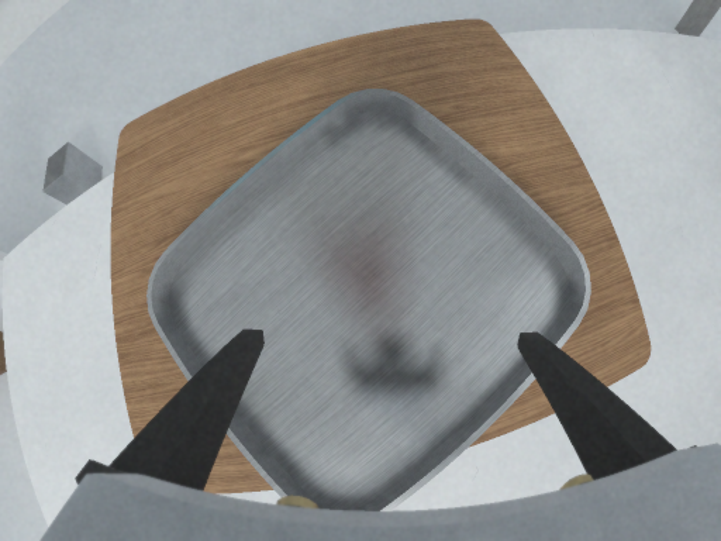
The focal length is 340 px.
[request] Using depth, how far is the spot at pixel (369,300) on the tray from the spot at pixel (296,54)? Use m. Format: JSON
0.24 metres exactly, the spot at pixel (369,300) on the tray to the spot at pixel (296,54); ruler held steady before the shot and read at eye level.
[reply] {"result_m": 0.24}
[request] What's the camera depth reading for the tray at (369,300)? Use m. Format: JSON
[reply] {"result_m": 0.209}
